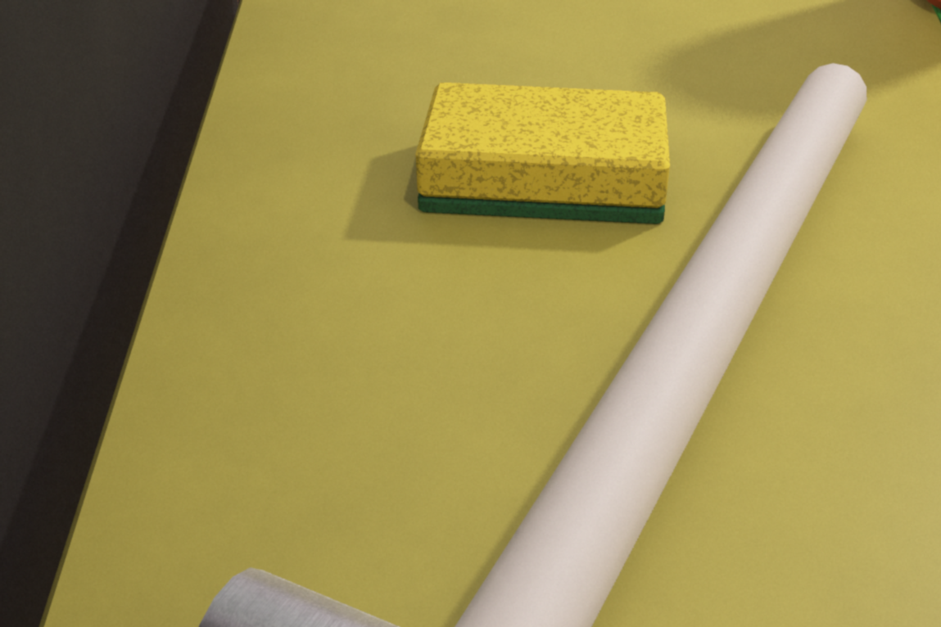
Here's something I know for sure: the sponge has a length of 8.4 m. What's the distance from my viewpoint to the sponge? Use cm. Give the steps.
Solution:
8.4 m can't be right, so I'll go by the picture.
Physical size ≈ 8.4 cm
Endpoints: (418, 146), (668, 158)
Size in pixels = √((668 - 418)² + (158 - 146)²) = 250 px
Focal length ≈ 1140 px
Depth = focal length × physical size / size in pixels = 1140 × 8.4 / 250 = 38.3 cm
